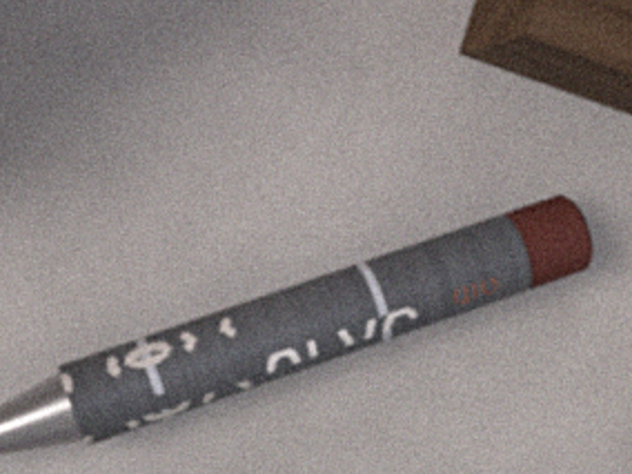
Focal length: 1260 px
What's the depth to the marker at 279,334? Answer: 0.226m
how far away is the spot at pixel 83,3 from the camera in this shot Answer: 0.231m
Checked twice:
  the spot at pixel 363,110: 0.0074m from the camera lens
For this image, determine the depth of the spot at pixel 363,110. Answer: 0.0074m can't be right. It looks like about 0.243m.
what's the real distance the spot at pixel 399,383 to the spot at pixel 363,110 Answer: 0.054m
